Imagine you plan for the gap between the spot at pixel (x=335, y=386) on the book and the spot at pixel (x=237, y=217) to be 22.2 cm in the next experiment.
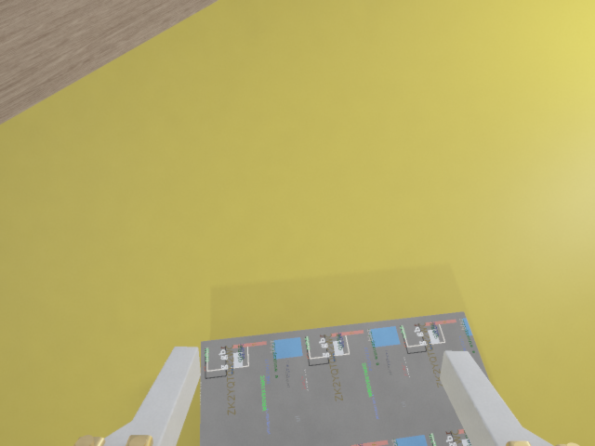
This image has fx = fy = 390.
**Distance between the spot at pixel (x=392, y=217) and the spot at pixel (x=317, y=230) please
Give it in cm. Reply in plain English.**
In the real scene, the spot at pixel (x=392, y=217) and the spot at pixel (x=317, y=230) are separated by 8.2 cm, point to point.

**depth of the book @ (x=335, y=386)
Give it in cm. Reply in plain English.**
The z-distance from the camera to the book @ (x=335, y=386) is 28.9 cm.

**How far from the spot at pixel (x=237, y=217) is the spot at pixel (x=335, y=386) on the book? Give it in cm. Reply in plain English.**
Measured in 3D, the distance from the spot at pixel (x=335, y=386) on the book to the spot at pixel (x=237, y=217) is 19 cm.

